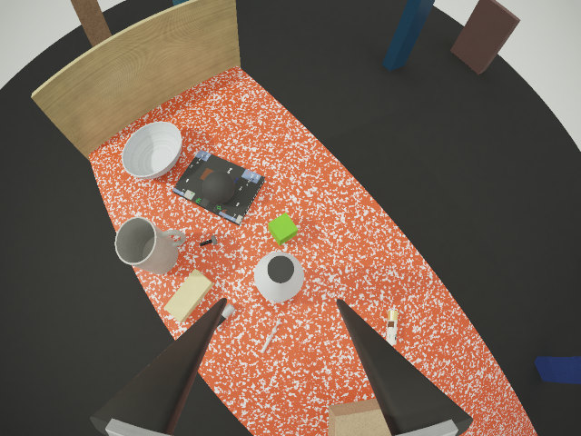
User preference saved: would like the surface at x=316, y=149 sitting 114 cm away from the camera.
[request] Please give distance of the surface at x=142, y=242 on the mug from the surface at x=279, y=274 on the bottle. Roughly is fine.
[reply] Roughly 35 cm in a straight line.
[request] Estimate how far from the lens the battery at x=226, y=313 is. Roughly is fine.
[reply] About 45 cm from the camera.
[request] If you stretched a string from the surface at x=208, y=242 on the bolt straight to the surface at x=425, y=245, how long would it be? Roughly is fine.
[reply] Somewhere around 125 cm.
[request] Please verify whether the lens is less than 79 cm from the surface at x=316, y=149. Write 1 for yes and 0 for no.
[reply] 1
